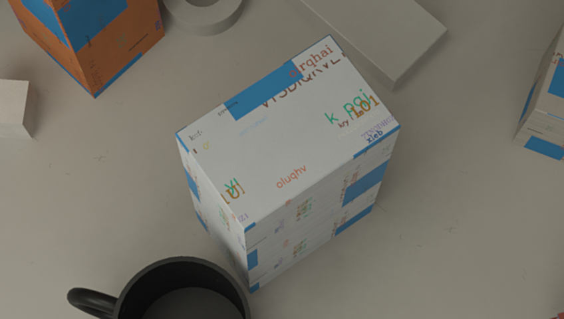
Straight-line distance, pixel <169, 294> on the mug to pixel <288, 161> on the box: 7in.
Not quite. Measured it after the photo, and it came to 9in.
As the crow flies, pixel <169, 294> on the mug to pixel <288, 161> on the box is 9in.
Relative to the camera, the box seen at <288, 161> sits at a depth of 25in.
